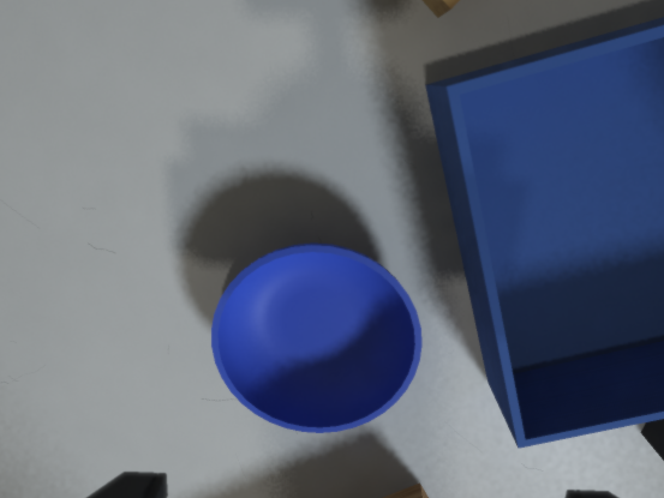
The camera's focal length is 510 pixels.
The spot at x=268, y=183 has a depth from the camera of 22.5 centimetres.
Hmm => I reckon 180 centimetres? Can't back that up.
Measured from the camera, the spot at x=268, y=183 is 22.5 centimetres away.
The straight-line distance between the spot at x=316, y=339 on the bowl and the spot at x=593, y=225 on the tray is 13.6 centimetres.
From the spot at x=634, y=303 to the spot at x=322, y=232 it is 14.8 centimetres.
